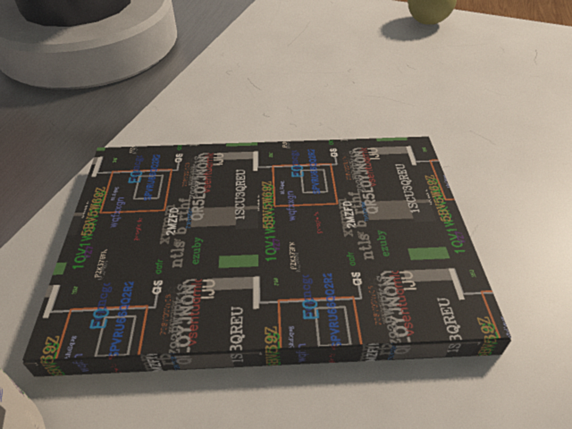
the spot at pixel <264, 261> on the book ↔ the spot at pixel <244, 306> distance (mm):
25
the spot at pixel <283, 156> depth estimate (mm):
273
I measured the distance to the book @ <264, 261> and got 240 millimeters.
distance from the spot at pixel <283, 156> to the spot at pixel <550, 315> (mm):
167
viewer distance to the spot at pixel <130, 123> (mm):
345
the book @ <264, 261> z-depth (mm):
240
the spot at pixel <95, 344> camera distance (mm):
209
